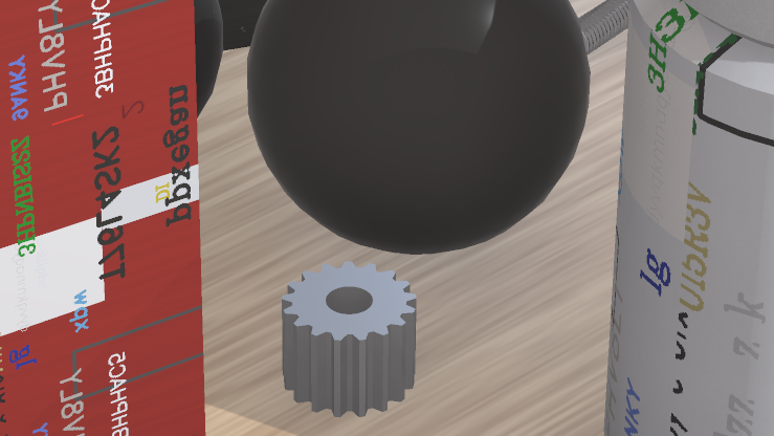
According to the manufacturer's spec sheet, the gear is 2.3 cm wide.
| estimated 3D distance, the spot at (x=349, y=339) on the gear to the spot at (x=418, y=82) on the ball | 4.6 cm |
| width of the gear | 2.3 cm |
